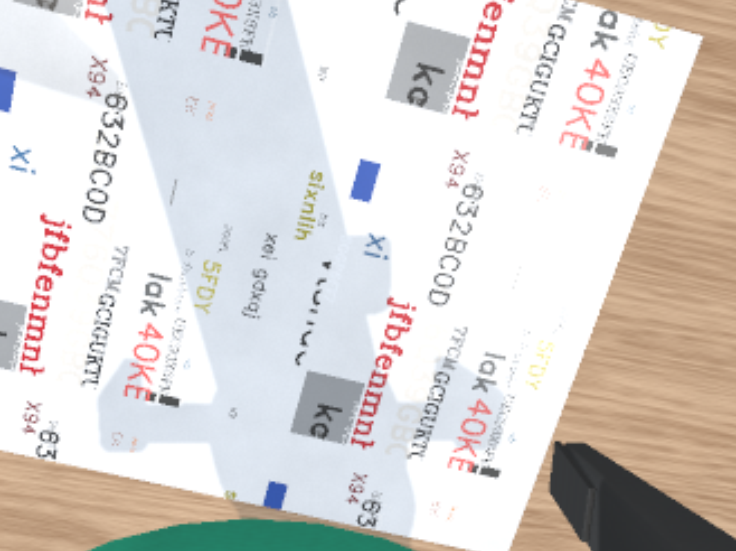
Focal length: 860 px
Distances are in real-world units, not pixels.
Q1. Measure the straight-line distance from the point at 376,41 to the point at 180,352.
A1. approximately 0.132 m

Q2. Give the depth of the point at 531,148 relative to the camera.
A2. approximately 0.318 m

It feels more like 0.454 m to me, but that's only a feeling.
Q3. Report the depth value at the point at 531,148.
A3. approximately 0.318 m

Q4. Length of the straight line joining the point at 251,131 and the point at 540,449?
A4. approximately 0.167 m

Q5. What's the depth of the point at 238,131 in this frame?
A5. approximately 0.3 m

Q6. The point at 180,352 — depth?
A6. approximately 0.317 m

